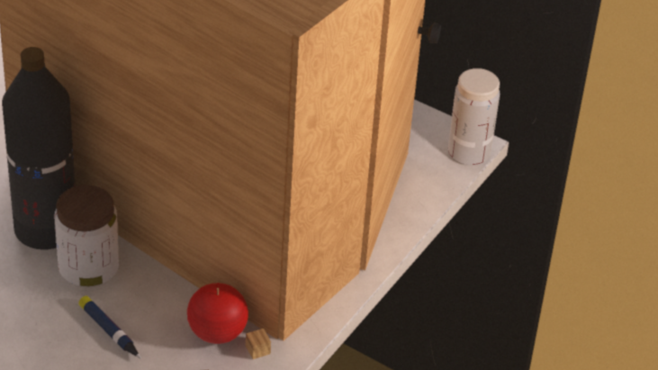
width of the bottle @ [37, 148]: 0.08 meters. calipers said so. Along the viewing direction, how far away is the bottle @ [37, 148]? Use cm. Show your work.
Actual size ~ 8.0 cm (your figure)
Endpoints: (6, 150), (72, 145)
Size in pixels = sqrt((72 - 6)**2 + (150 - 145)**2) = 66 px
Focal length ~ 1820 px
Depth = focal length * actual size / size in pixels = 1820 * 8.0 / 66 = 220.6 cm
